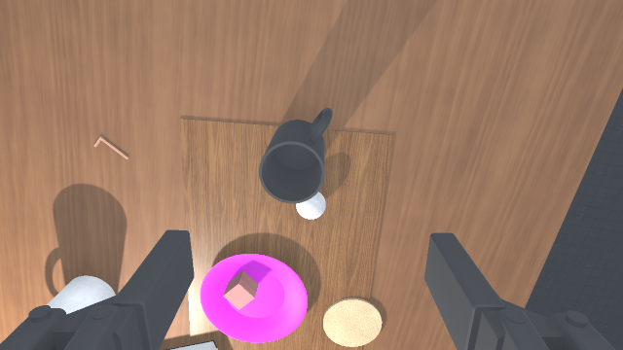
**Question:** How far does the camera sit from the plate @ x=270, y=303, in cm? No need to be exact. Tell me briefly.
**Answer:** Somewhere near 58 centimetres.

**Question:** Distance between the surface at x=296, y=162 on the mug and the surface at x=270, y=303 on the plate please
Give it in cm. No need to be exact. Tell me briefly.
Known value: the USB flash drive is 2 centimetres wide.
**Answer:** ~23 centimetres

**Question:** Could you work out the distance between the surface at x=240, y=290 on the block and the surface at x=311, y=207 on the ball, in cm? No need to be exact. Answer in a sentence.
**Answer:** It comes to 16 centimetres.

